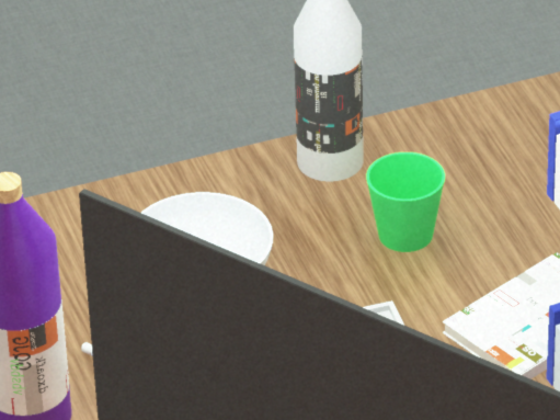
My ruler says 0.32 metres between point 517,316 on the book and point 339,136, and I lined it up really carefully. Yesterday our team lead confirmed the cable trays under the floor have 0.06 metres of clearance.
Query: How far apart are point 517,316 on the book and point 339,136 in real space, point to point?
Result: 0.32 metres
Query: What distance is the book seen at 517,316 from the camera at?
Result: 3.41 metres
